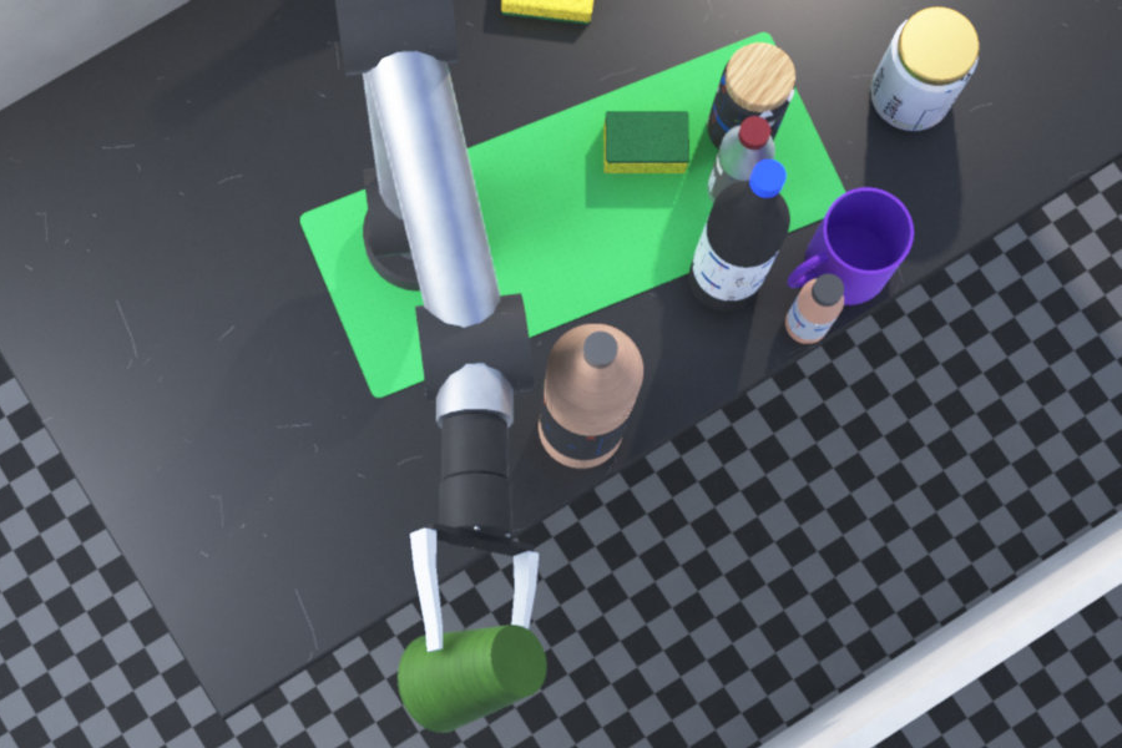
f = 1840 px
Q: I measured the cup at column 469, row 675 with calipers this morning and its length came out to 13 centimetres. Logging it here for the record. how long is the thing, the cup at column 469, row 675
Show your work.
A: True span = 13.0 cm, as given
There's nothing to calculate: the length is 13.0 cm.
